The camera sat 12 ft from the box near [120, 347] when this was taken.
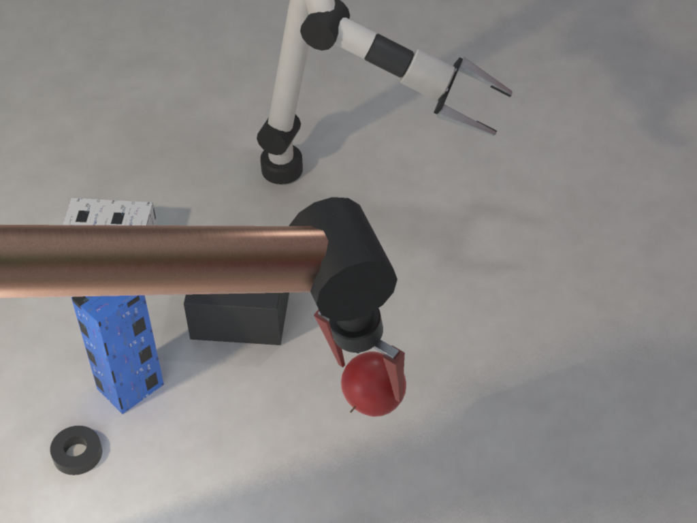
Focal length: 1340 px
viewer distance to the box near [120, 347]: 12 ft
